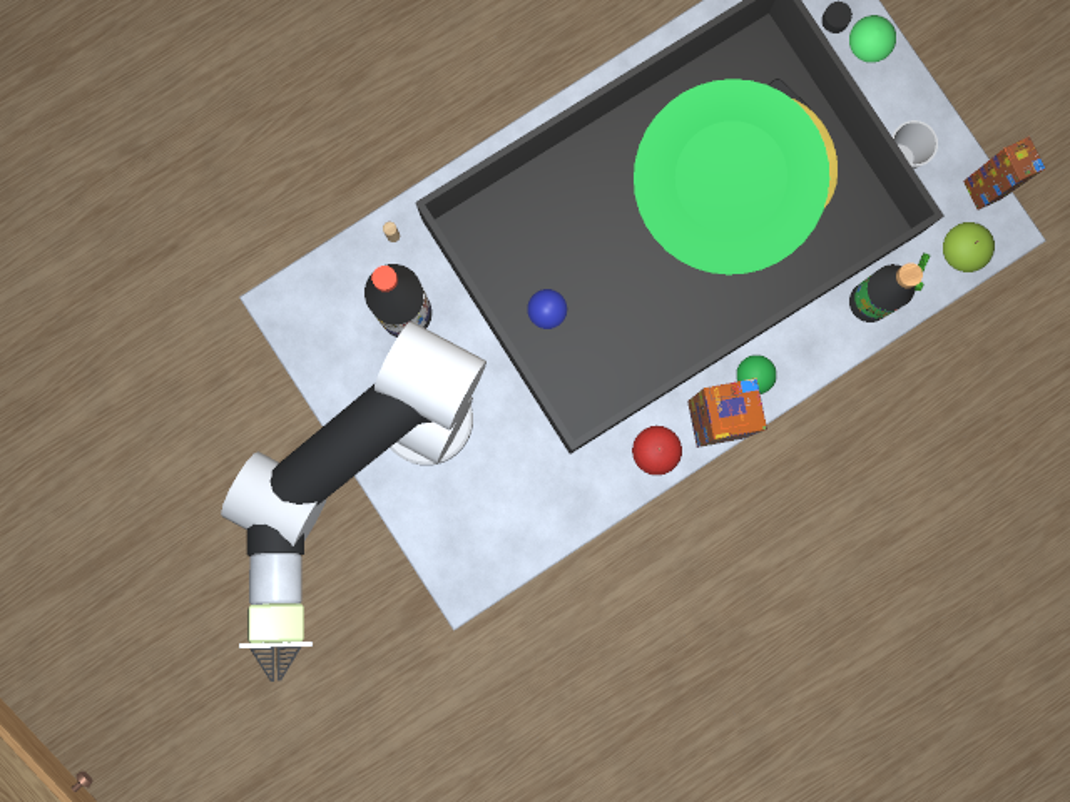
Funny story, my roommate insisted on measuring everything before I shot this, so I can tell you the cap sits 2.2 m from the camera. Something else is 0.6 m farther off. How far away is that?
2.8 m

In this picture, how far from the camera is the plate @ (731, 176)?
2.11 m

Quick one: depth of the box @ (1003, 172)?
2.05 m

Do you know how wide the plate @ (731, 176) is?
0.28 m

